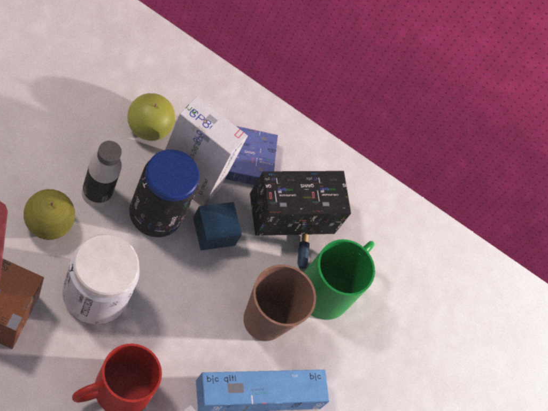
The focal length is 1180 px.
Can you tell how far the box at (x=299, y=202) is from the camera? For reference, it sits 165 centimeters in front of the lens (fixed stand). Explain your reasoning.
Distance = 165.0 cm (from the question)
There's nothing to calculate: the depth is 165.0 cm.
